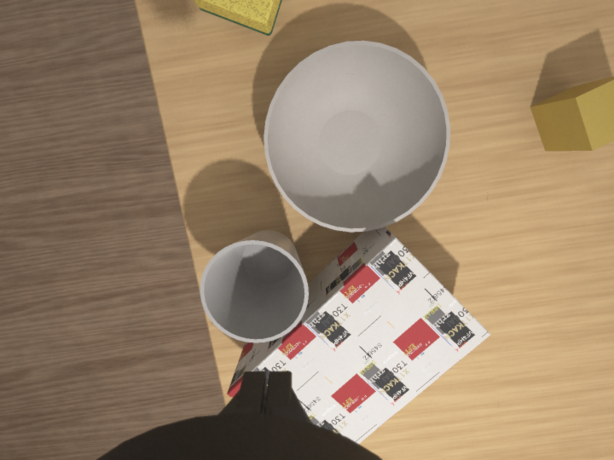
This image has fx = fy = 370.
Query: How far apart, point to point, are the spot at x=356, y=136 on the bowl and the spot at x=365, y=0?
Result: 12 cm
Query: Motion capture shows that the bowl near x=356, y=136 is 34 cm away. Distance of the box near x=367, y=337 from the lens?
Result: 30 cm
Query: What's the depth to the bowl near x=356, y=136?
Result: 34 cm
